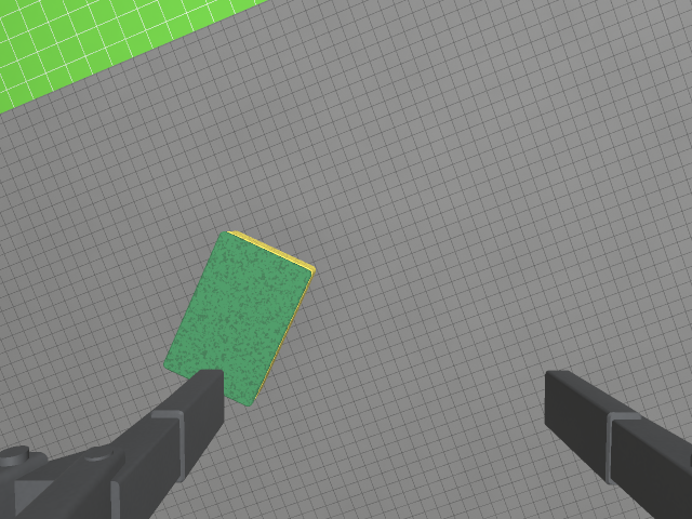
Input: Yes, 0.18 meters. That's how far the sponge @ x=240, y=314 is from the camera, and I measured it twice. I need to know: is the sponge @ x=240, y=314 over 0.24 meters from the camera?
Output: no
